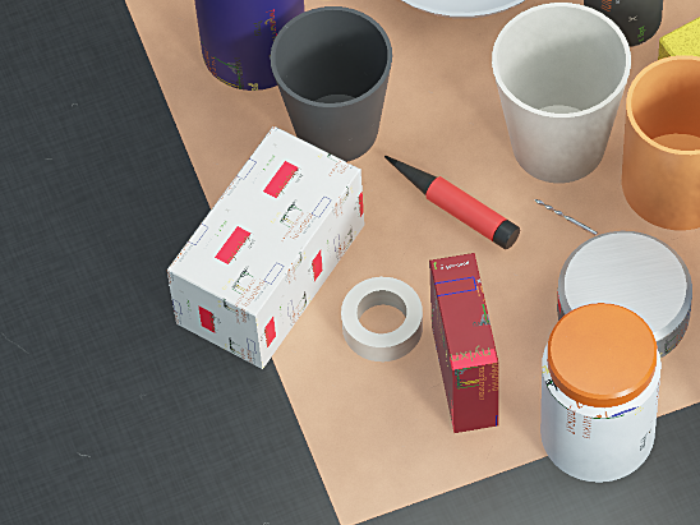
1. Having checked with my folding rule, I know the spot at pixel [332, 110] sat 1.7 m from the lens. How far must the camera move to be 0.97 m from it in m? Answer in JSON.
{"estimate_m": 0.73}
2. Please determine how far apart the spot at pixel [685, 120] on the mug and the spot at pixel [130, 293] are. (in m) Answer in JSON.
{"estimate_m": 0.32}
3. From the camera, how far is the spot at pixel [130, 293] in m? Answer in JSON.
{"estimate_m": 1.73}
